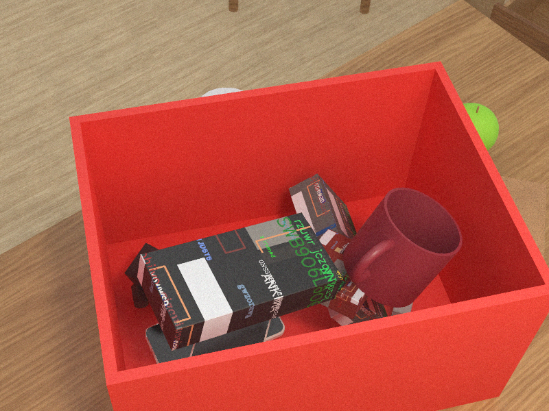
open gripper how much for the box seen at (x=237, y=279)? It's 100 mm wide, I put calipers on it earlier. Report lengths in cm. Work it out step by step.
Actual size ≈ 10.0 cm (your figure)
No estimate is needed, so the answer is 10.0 cm.
